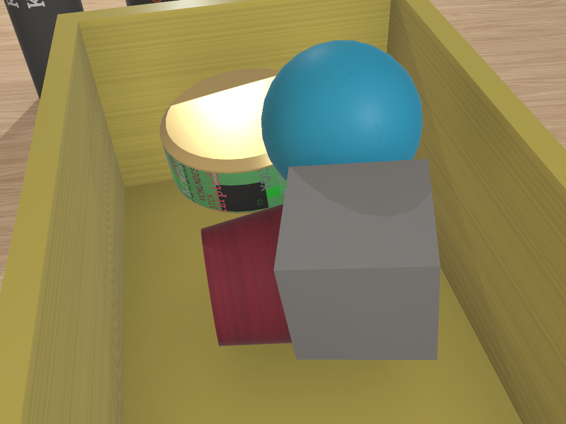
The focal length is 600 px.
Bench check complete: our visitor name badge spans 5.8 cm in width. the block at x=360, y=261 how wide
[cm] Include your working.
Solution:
Distance ≈ 18.5 cm
Endpoints: (275, 259), (439, 259)
Size in the image = 439 − 275 = 164 px
Real size = distance × size in the image ÷ focal length = 18.5 × 164 ÷ 600 = 5.1 cm
